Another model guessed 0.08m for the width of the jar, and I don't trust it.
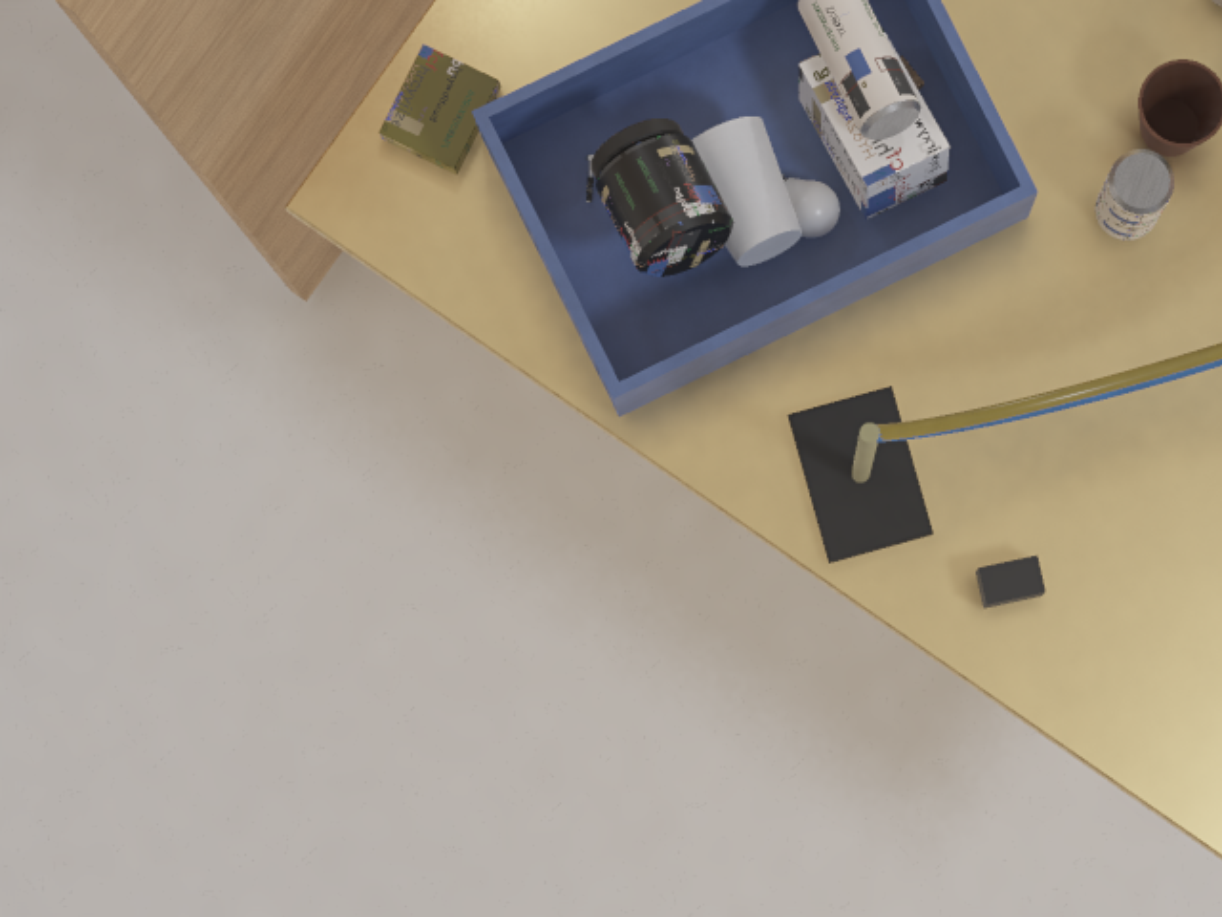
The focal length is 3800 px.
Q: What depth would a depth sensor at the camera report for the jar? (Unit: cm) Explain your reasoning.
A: True size ~ 8.3 cm
Opposite edges: (614, 220), (708, 172)
Size in pixels = sqrt((708 - 614)**2 + (220 - 172)**2) = 106 px
Distance from the camera = focal length * true size / size in pixels = 3800 * 8.3 / 106 = 297.5 cm
